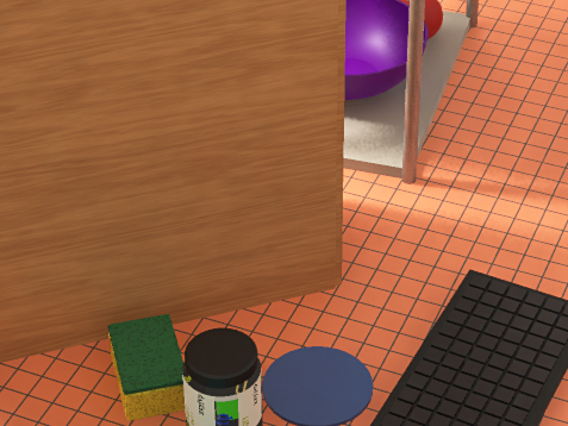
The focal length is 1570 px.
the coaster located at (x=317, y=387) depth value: 1.44 m.
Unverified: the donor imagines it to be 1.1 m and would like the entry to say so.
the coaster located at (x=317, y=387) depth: 1.44 m.
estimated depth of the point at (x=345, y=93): 1.73 m.
